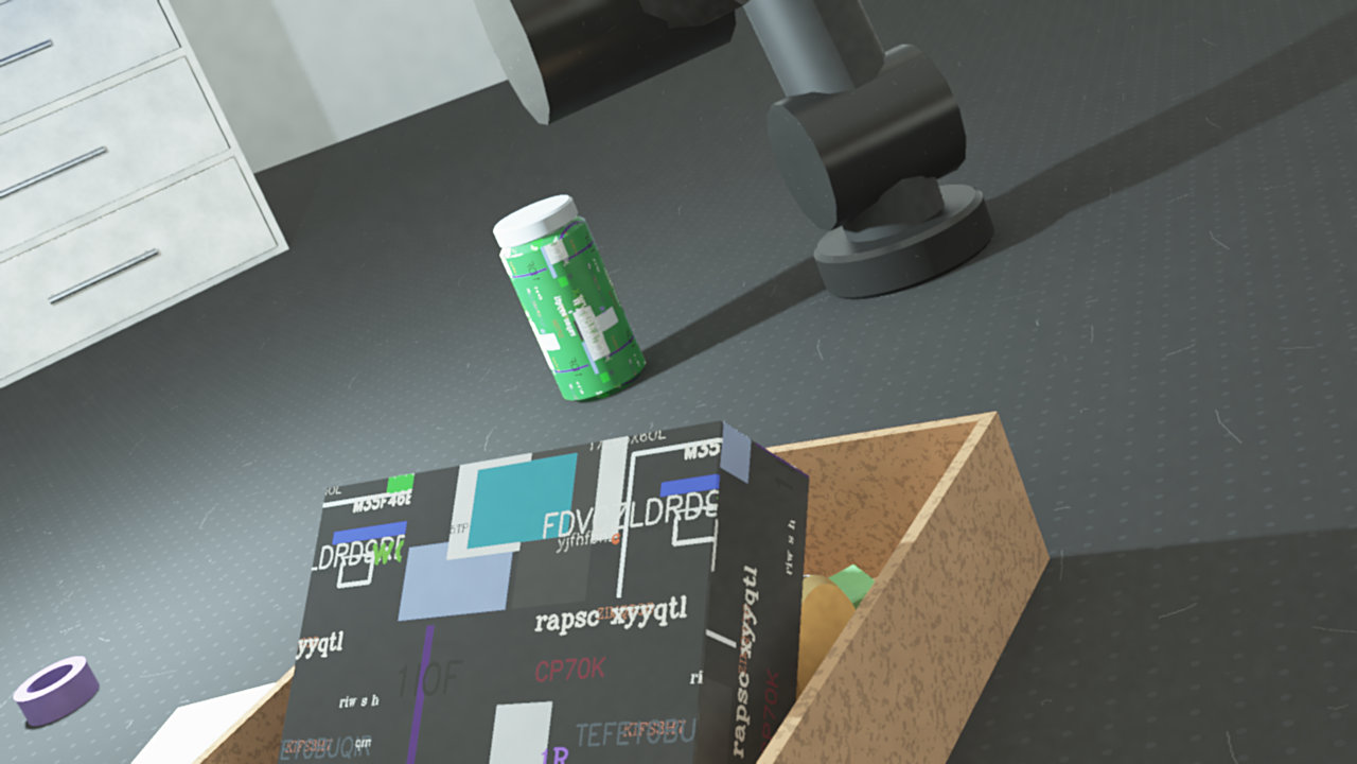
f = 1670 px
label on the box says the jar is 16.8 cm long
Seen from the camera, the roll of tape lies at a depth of 118.4 cm.
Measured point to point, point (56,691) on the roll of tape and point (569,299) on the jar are 48.4 cm apart.
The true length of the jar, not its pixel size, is 16.8 cm.
